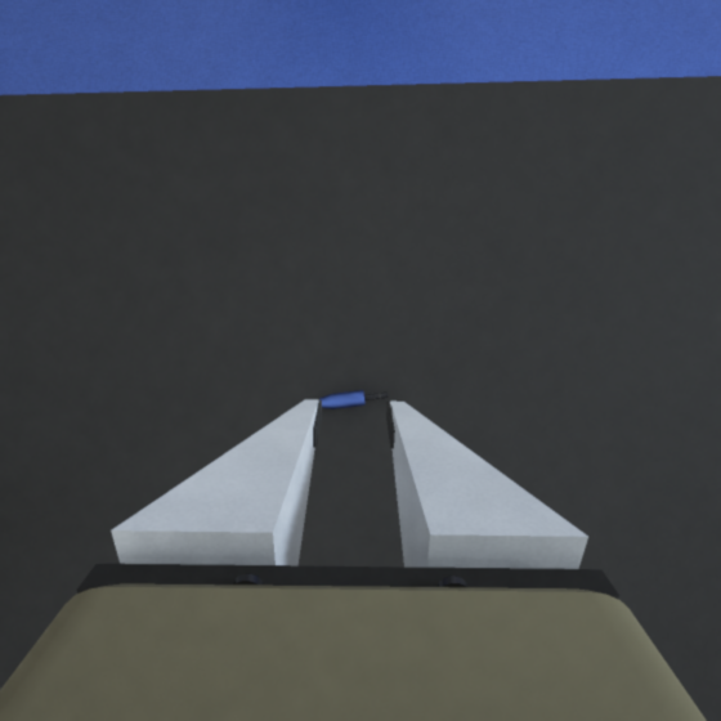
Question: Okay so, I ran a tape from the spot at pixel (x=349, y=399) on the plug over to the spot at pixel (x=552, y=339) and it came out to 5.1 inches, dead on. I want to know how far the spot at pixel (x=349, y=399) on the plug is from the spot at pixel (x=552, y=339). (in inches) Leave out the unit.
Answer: 5.1

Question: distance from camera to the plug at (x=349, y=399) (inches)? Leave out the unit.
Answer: 8.5

